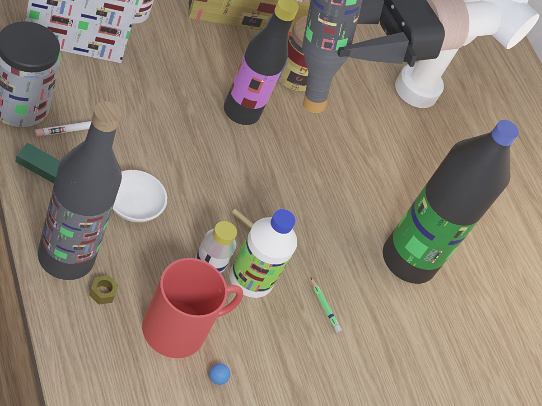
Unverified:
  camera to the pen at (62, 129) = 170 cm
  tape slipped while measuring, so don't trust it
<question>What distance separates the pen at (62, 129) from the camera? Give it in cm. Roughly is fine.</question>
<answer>152 cm</answer>
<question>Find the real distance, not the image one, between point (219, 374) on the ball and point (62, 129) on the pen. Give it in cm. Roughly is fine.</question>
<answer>43 cm</answer>
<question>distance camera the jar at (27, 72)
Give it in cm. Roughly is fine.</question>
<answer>142 cm</answer>
